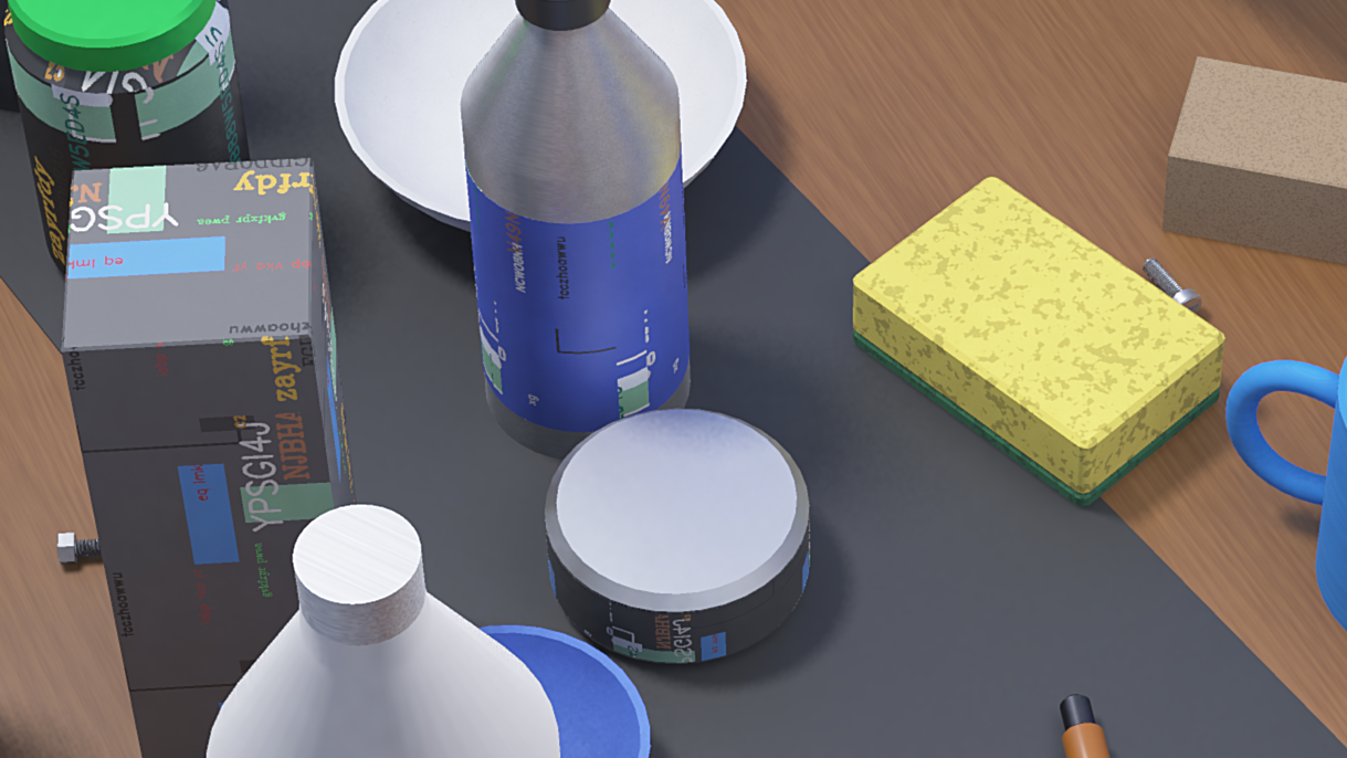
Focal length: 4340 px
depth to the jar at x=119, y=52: 1.41 meters.
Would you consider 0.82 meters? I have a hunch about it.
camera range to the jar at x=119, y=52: 1.41 meters.
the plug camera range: 1.35 meters.
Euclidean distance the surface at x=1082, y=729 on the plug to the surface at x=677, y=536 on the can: 0.14 meters.
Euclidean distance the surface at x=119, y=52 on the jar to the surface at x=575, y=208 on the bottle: 0.17 meters.
